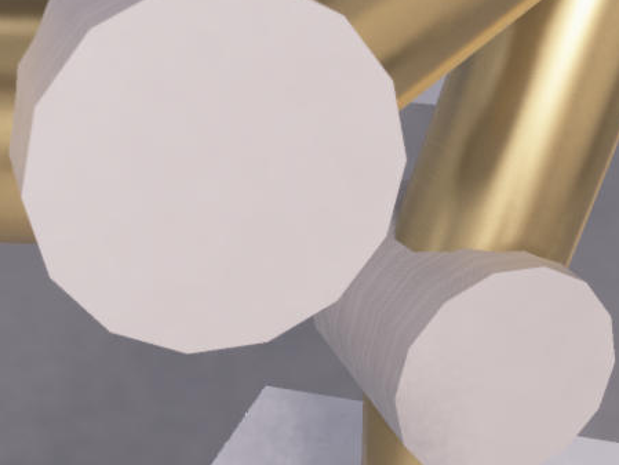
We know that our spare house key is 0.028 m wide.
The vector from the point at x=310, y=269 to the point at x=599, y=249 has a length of 3.269 m.
